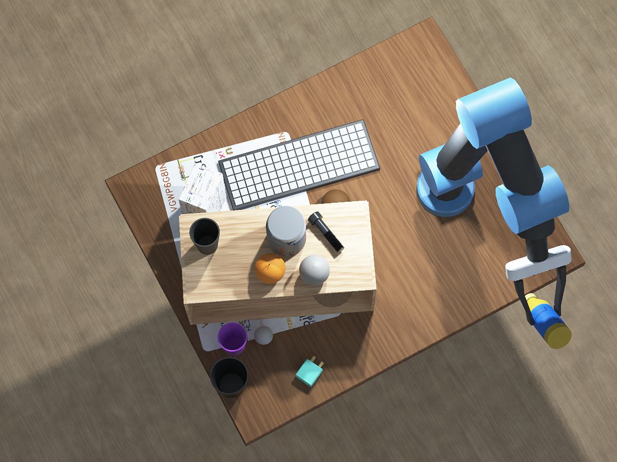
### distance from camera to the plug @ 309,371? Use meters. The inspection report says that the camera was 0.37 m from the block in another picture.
3.51 m

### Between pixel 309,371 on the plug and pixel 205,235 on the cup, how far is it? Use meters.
0.39 m

